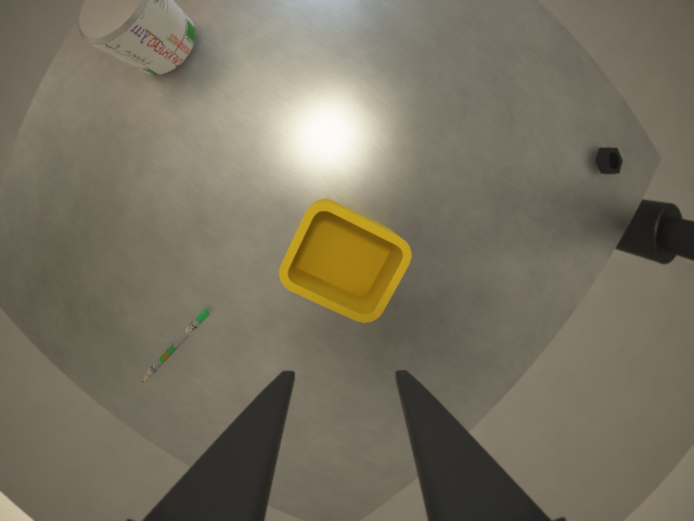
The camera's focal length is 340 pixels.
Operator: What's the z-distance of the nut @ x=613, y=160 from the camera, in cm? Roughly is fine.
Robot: 31 centimeters
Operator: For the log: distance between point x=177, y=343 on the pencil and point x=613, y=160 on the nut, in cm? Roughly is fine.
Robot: 56 centimeters
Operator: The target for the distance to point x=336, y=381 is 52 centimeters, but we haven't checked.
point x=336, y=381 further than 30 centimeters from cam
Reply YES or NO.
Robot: YES
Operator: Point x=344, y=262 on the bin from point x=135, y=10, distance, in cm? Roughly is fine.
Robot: 29 centimeters
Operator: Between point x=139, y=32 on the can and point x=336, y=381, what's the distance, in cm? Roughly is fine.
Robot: 39 centimeters
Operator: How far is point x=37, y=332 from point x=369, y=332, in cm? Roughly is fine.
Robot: 47 centimeters
